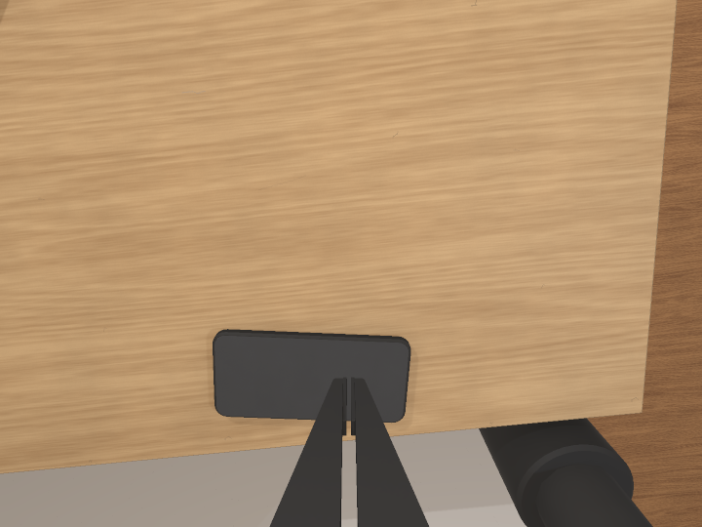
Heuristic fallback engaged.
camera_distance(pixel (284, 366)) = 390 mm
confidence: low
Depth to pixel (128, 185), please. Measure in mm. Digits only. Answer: 289
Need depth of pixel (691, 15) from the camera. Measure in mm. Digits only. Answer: 886
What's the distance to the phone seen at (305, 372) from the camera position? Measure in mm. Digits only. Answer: 318
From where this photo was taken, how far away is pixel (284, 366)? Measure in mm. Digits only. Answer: 316
